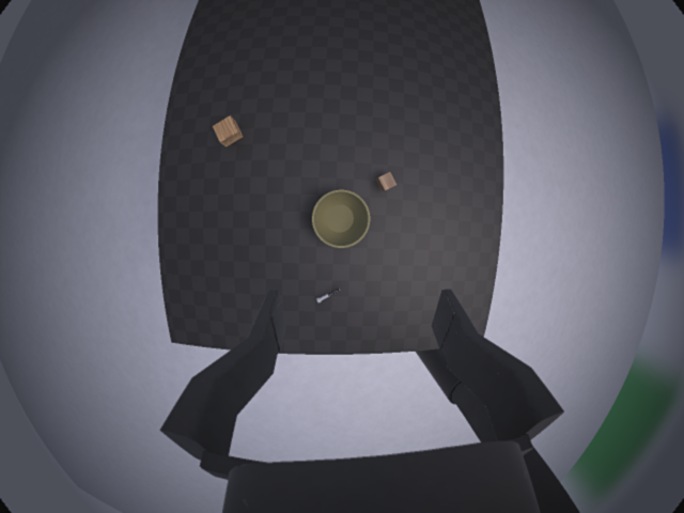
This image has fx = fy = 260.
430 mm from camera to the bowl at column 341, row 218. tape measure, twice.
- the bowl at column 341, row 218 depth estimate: 430 mm
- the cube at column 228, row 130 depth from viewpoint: 358 mm
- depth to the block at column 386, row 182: 409 mm
